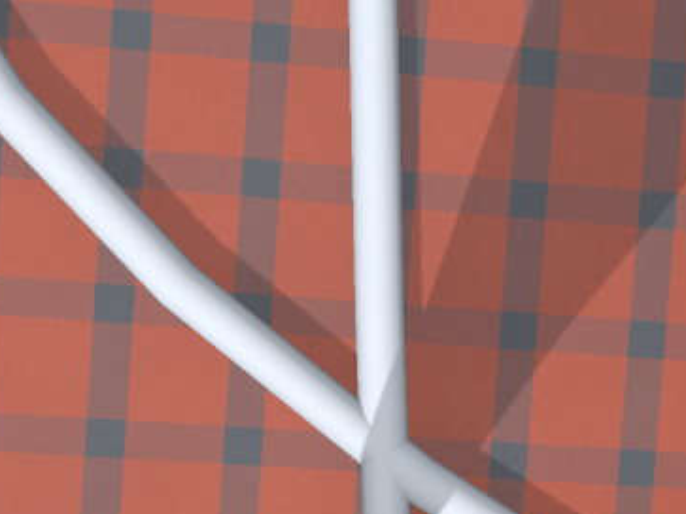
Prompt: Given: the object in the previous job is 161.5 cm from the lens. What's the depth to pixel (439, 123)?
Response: I'd say 13.5 cm.

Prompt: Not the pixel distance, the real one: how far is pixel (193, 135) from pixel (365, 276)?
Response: Close to 2.6 cm.

